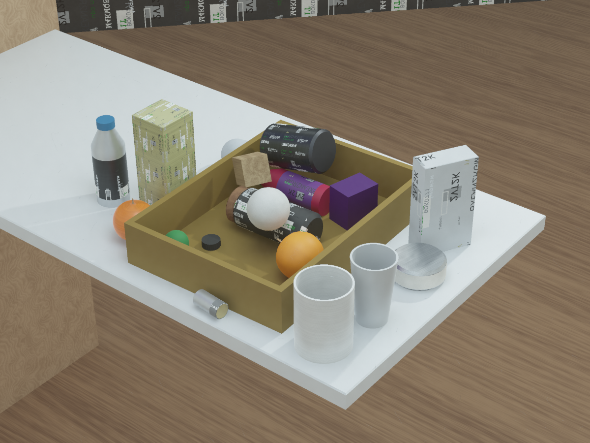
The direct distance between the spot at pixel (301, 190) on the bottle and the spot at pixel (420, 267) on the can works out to 0.3 m.
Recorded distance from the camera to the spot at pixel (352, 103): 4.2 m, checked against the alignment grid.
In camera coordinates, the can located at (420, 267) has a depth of 1.8 m.
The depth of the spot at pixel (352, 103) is 4.2 m.
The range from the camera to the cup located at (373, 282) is 1.7 m.
